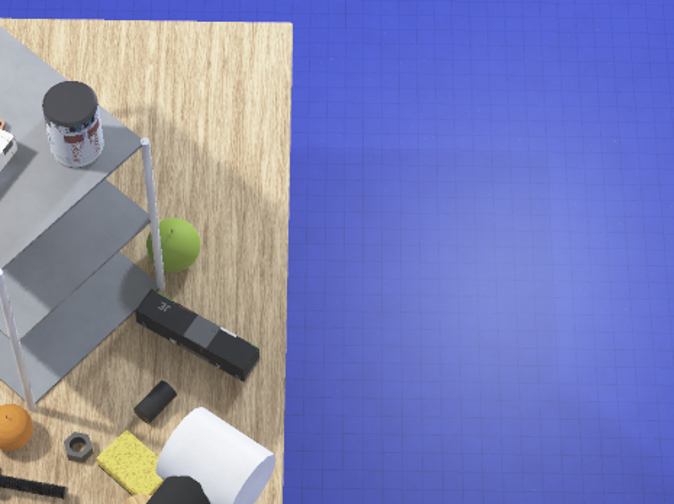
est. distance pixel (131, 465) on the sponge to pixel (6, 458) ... 0.19 m.
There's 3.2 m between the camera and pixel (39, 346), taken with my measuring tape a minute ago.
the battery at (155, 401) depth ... 3.13 m.
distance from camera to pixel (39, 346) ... 3.2 m.
